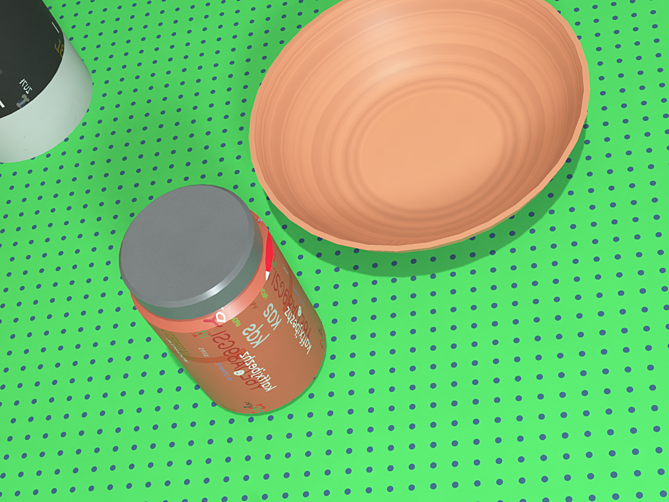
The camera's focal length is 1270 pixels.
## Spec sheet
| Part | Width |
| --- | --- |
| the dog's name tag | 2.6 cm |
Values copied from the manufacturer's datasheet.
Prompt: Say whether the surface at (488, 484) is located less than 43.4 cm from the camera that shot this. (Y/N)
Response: N

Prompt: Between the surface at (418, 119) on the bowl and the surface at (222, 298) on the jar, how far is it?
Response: Just about 20.2 cm.

